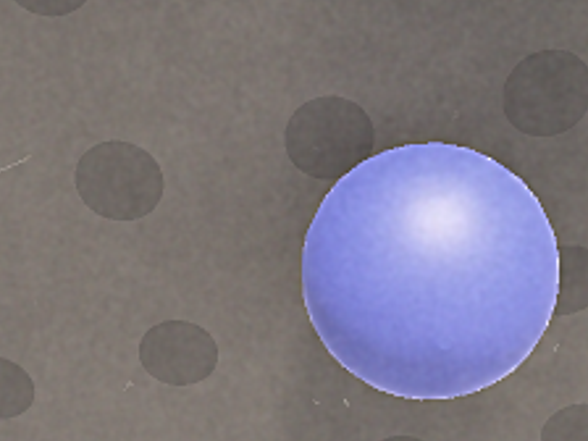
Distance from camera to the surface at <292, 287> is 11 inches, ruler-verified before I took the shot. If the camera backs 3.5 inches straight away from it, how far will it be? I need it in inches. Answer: 14.5 inches
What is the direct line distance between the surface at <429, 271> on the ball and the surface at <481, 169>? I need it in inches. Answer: 1.2 inches
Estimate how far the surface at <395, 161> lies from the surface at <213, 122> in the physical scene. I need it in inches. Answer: 2.2 inches
